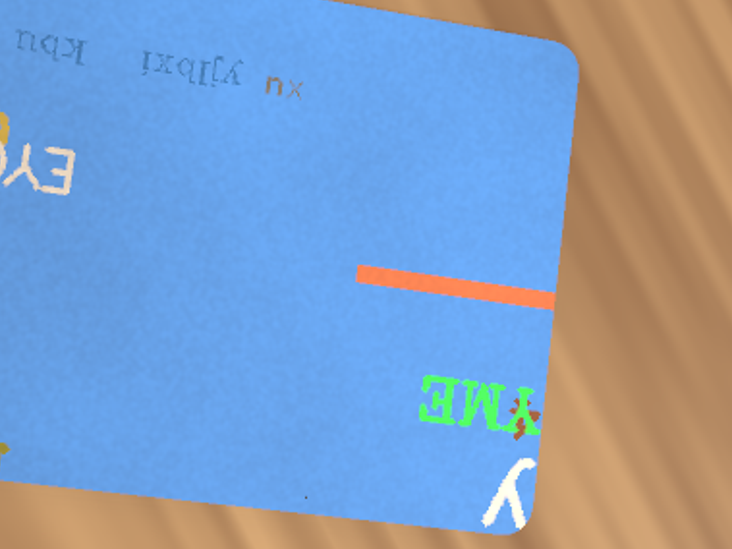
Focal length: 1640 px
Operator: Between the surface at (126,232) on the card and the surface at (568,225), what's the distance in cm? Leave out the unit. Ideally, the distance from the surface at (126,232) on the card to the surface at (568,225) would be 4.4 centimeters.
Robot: 4.8
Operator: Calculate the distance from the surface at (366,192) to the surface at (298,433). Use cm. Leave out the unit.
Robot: 2.6
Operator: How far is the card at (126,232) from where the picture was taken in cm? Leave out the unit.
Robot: 16.9
